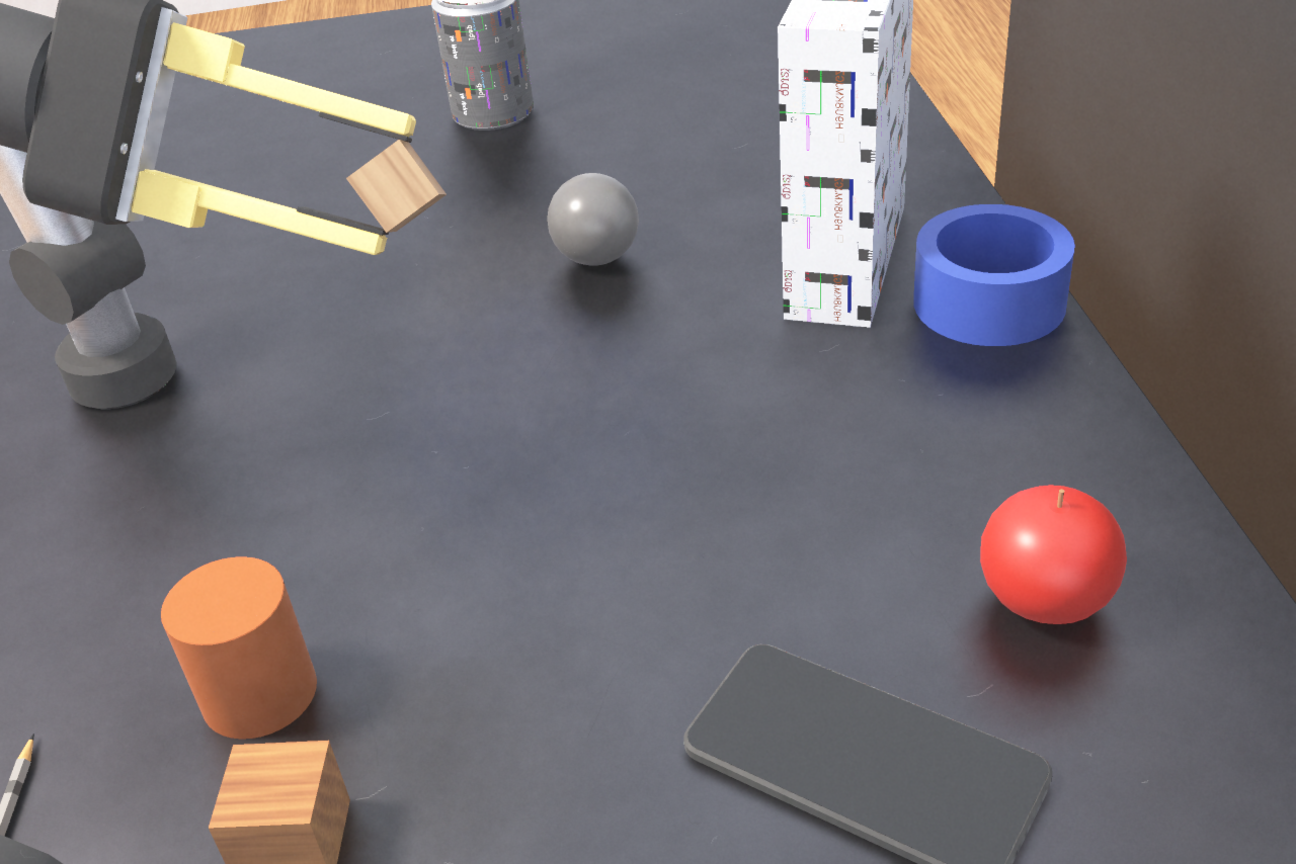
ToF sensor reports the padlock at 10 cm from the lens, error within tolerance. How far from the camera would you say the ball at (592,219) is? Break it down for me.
Actual size ≈ 6.4 cm
Edges: (549, 205), (635, 233)
Size in pixels = √((635 - 549)² + (233 - 205)²) = 90 px
Focal length ≈ 1360 px
Distance = focal length × actual size / size in pixels = 1360 × 6.4 / 90 = 96.7 cm
